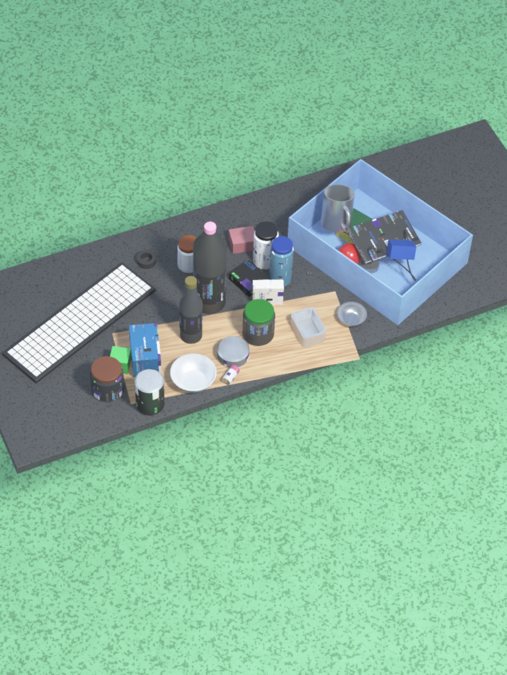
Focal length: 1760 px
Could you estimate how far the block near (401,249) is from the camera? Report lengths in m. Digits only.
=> 4.7
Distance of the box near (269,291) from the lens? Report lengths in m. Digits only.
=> 4.69
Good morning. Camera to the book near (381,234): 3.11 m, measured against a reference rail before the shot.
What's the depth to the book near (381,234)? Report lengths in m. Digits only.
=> 3.11
